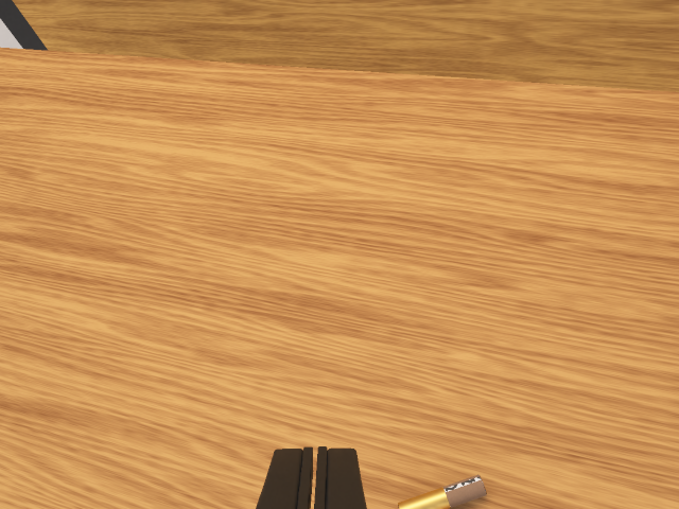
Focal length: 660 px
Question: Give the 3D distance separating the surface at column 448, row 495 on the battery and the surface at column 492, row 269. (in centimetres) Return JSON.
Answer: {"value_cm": 13.9}

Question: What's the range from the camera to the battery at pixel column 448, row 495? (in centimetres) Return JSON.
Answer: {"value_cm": 33}

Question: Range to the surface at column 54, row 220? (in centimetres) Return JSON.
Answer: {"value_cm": 50.4}

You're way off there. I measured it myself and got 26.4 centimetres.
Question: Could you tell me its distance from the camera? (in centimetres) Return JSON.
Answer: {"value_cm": 26.4}

